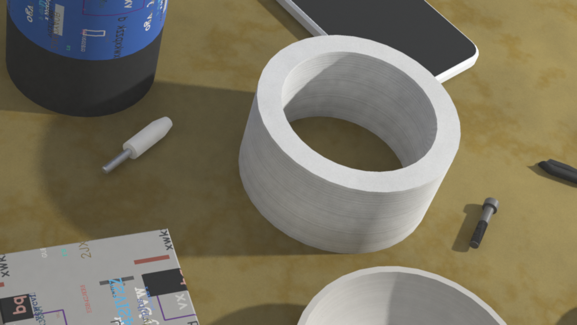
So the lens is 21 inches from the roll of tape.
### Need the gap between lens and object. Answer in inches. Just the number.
21

